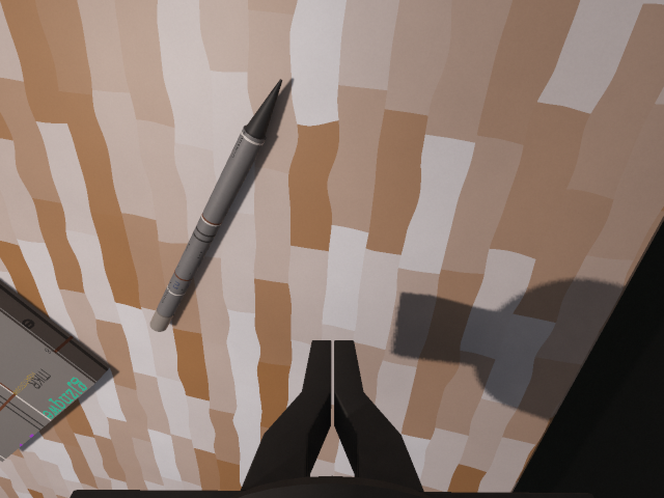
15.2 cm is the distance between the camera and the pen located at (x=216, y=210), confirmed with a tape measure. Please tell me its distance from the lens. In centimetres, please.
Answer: 15.2 cm
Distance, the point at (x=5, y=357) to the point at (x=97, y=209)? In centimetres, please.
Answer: approx. 12.6 cm
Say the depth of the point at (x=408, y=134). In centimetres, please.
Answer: approx. 13.2 cm
